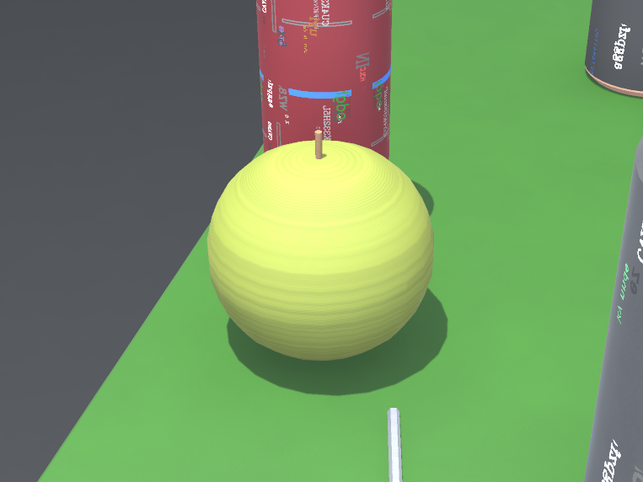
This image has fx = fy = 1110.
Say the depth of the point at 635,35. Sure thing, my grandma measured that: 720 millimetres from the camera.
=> 720 millimetres
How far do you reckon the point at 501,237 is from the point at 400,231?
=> around 146 millimetres
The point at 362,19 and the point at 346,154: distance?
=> around 69 millimetres
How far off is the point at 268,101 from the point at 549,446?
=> around 213 millimetres
